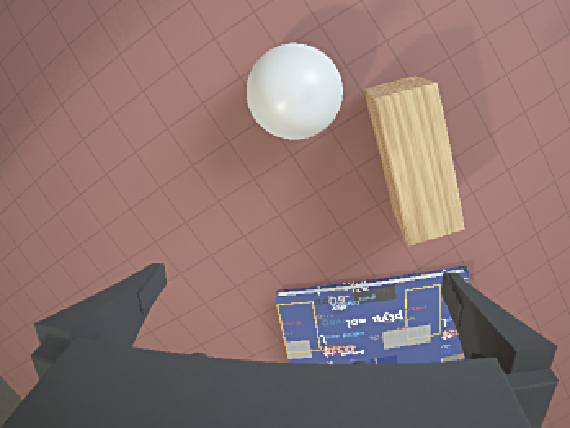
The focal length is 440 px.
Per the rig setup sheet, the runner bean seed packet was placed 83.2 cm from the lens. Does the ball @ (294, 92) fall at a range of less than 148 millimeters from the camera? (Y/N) N
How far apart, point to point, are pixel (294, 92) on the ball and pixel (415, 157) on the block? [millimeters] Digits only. 75
